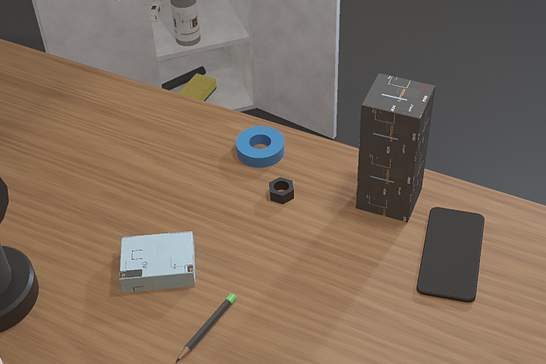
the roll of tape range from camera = 118.4 cm.
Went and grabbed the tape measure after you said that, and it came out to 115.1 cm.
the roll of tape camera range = 115.1 cm.
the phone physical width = 6.8 cm.
